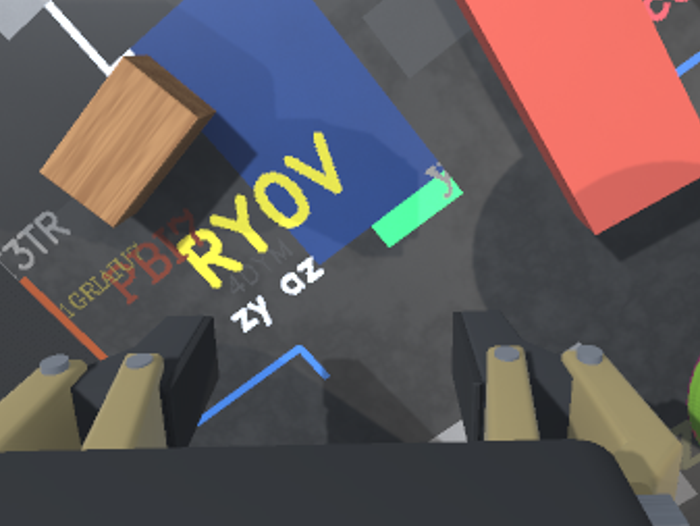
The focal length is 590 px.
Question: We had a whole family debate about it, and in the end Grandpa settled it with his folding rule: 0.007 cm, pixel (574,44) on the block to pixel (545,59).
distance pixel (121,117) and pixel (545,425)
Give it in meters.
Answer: Approx. 0.116 meters.

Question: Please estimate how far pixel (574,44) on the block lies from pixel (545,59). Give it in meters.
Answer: 0.007 cm can't be right. It looks like about 0.007 meters.

